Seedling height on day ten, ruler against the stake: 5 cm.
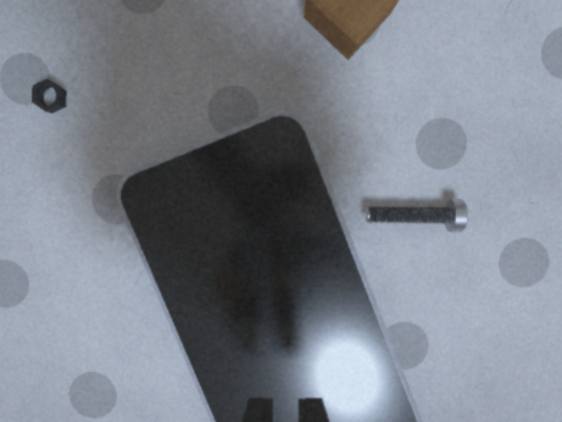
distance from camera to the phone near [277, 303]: 16 cm
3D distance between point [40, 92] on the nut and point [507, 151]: 16 cm
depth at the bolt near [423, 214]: 15 cm
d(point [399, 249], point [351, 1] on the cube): 8 cm
